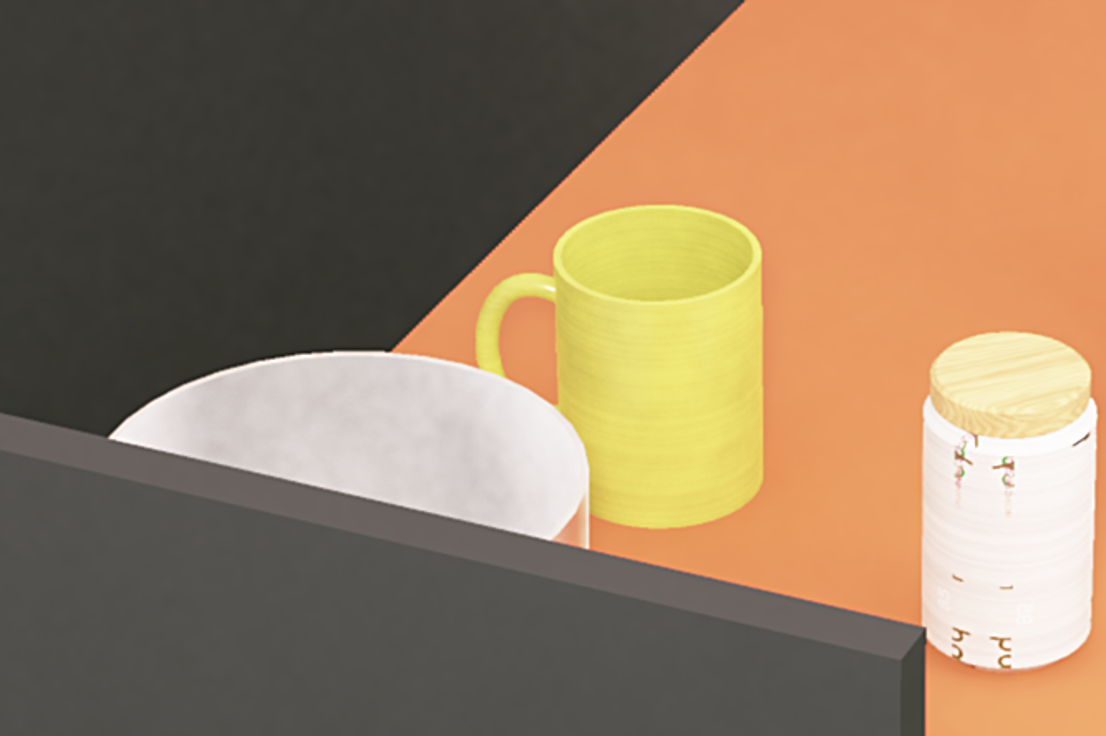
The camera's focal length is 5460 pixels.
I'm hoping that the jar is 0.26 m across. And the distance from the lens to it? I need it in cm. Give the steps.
Real size ~ 7.0 cm
Edge pixels: (922, 501), (1093, 504)
Size in the image = sqrt((1093 - 922)**2 + (504 - 501)**2) = 171 px
Distance = focal length * real size / size in the image = 5460 * 7.0 / 171 = 223.5 cm
